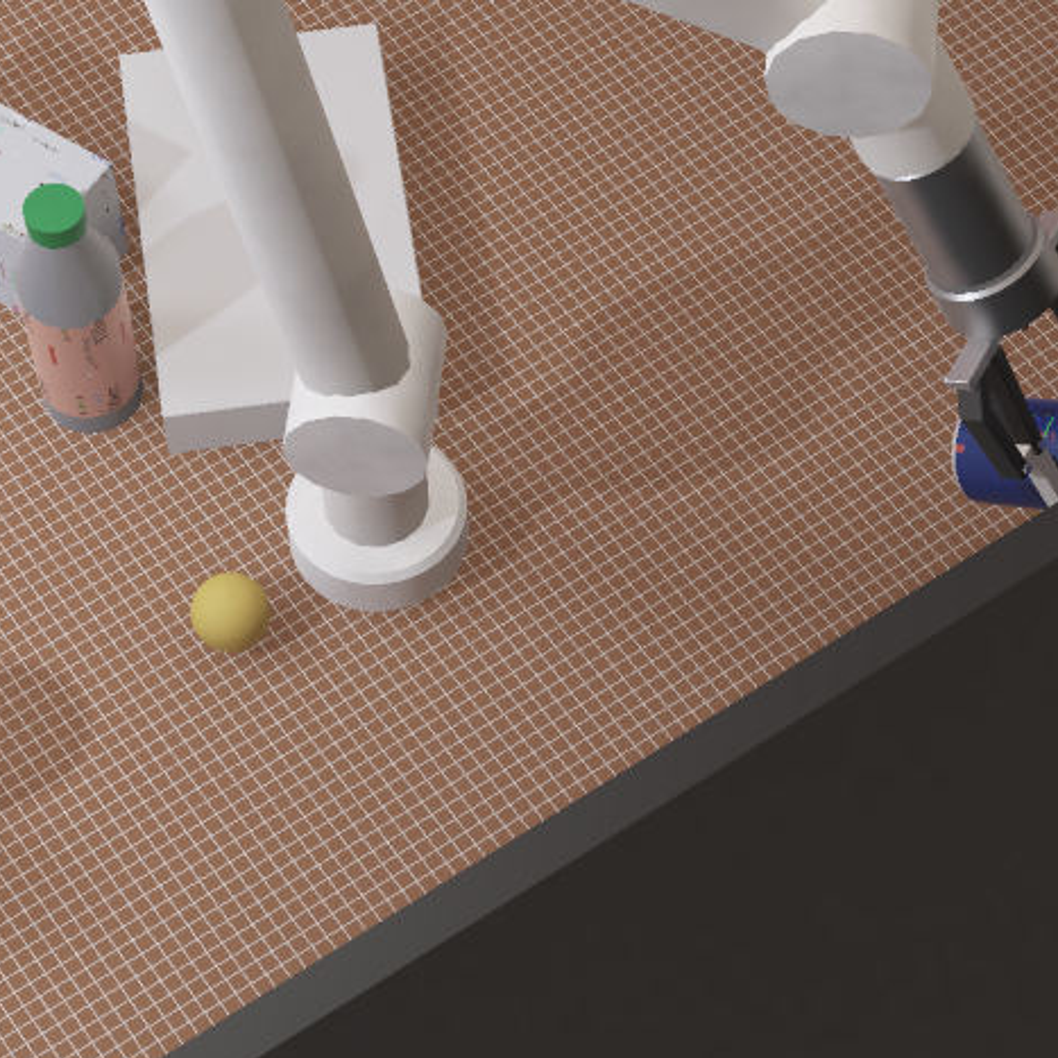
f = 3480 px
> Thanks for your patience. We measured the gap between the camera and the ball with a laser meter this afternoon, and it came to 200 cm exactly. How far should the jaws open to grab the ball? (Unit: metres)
0.04
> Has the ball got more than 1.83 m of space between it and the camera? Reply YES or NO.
YES
